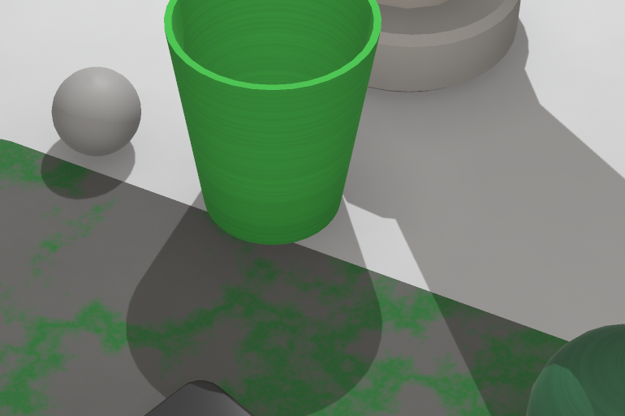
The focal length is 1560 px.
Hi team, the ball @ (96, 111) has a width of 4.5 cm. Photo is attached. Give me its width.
4.5 cm
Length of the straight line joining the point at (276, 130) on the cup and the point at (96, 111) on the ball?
Approximately 12.2 cm
